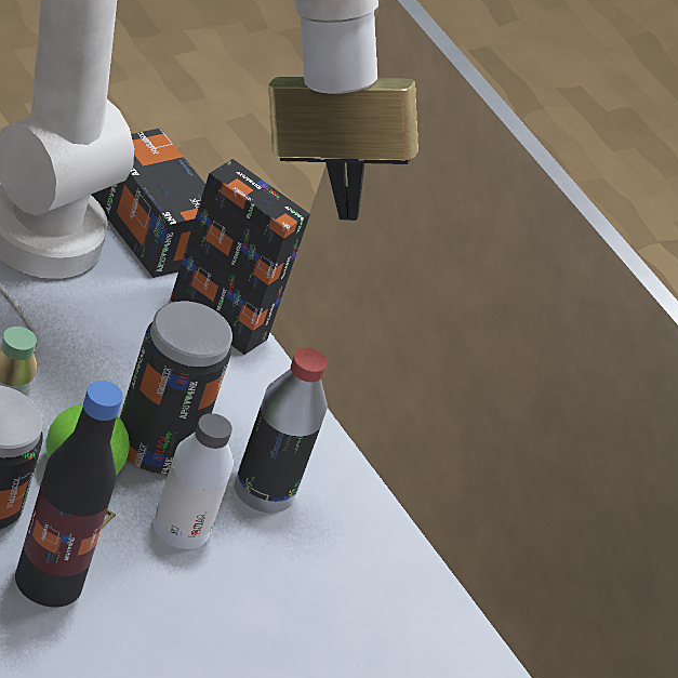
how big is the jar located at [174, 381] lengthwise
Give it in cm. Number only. 16
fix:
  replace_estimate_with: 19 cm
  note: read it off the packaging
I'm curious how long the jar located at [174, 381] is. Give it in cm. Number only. 19
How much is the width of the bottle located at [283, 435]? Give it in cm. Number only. 6
